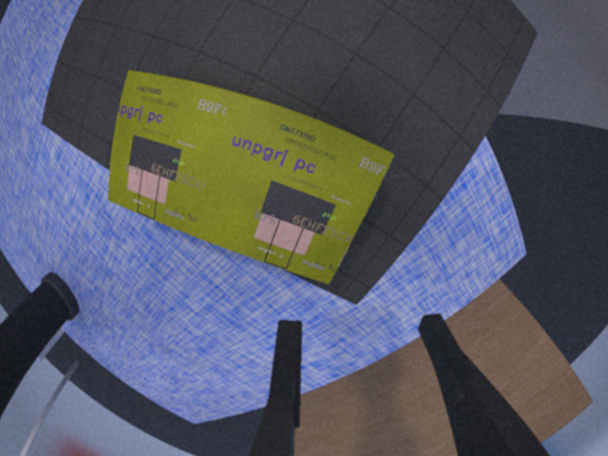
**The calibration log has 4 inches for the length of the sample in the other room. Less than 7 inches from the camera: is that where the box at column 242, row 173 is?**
yep

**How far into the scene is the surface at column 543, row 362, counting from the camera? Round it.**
approx. 9 inches

